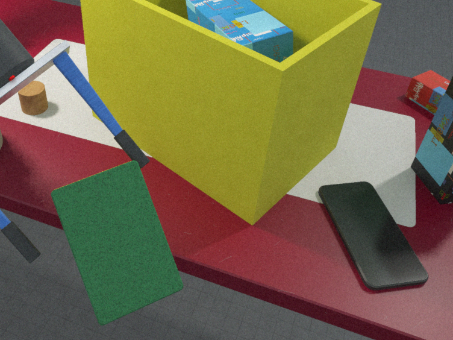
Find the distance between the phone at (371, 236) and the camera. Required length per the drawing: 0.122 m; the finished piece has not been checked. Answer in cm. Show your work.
Real span ≈ 15.0 cm
Endpoints: (337, 184), (400, 286)
Apparent span = √((400 − 337)² + (286 − 184)²) = 120 px
Focal length ≈ 500 px
Distance from the camera = focal length × real span / apparent span = 500 × 15.0 / 120 = 62.5 cm
